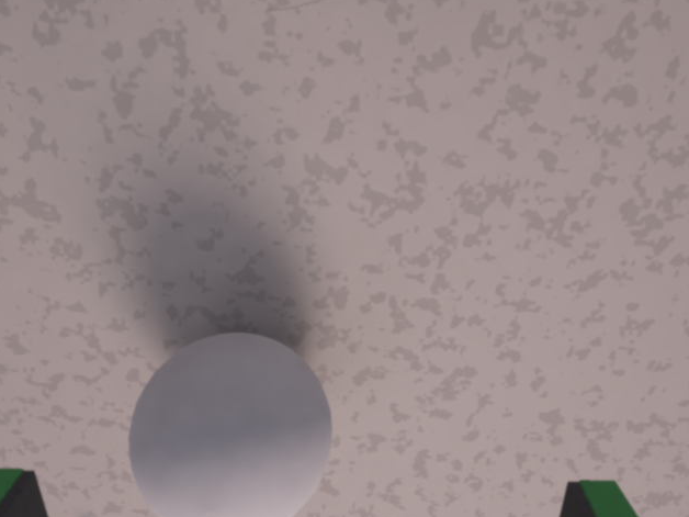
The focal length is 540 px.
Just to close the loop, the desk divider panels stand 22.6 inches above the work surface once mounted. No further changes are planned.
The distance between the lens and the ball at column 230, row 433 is 6.4 inches.
